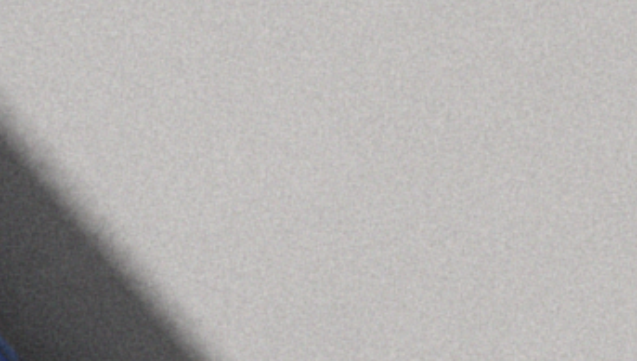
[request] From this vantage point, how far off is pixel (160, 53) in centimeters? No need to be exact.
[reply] It's 9 centimeters away.
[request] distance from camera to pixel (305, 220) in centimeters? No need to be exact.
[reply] I'd estimate 10 centimeters.
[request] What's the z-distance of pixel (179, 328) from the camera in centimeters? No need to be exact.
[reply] I'd estimate 10 centimeters.
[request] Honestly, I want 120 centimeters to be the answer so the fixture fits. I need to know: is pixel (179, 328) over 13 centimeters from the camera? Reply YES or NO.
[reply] NO
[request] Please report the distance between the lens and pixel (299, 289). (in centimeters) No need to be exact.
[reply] Estimated at 10 centimeters.
